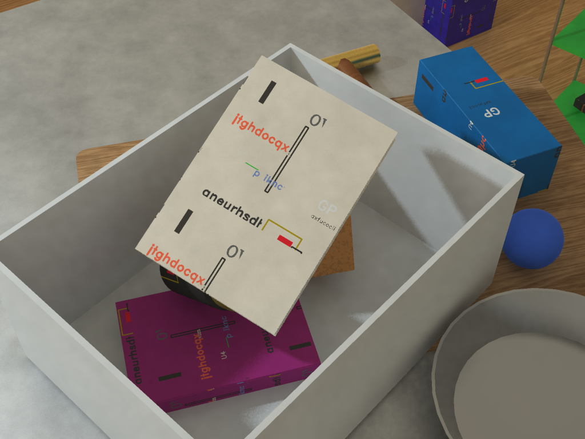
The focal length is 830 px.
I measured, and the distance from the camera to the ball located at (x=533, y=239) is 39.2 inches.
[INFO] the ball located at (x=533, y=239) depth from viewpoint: 39.2 inches
